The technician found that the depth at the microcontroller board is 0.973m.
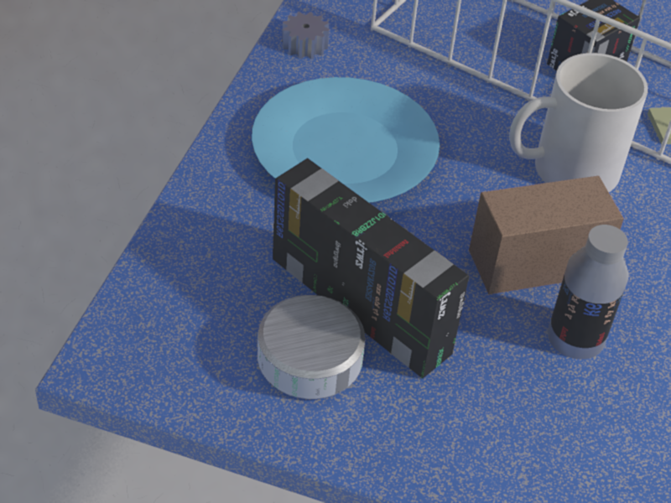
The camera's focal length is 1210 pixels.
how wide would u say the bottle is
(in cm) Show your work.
Depth: about 95.7 cm
Opposite edges: (562, 282), (620, 300)
Size in pixels = sqrt((620 - 562)^2 + (300 - 282)^2) = 61 px
Real size = depth * size in pixels / focal length = 95.7 * 61 / 1210 = 4.8 cm
